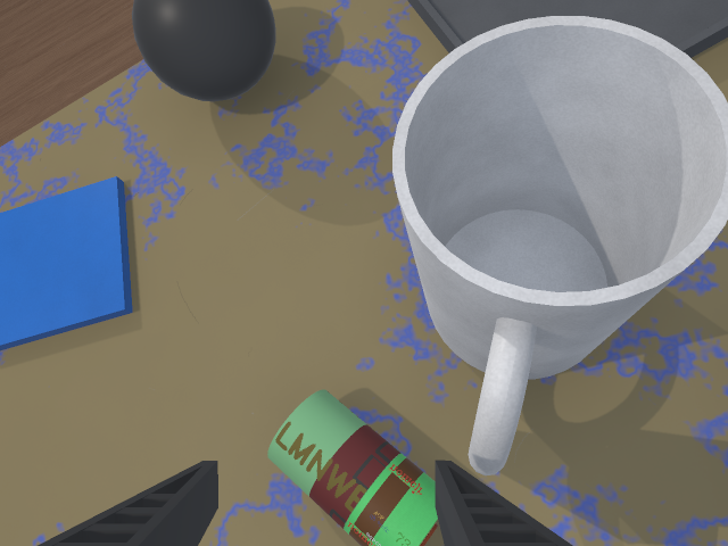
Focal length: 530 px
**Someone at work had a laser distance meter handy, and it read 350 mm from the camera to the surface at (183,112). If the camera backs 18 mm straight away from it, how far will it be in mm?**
368

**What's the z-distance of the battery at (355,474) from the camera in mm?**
218

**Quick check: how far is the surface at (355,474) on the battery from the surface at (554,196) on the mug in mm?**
158

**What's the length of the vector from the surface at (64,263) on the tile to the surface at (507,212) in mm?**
260

